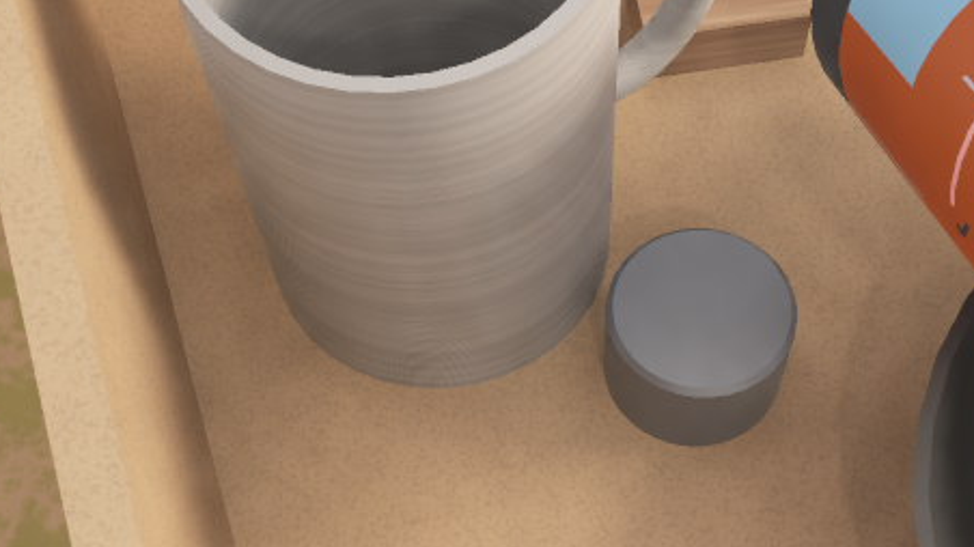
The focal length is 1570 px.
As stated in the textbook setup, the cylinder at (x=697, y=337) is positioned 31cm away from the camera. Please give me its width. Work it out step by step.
Distance from the camera ≈ 31.0 cm (given)
Endpoints: (606, 337), (794, 337)
Size in the image = 794 - 606 = 188 px
True size = distance from the camera · size in the image / focal length = 31.0 · 188 / 1570 = 3.7 cm
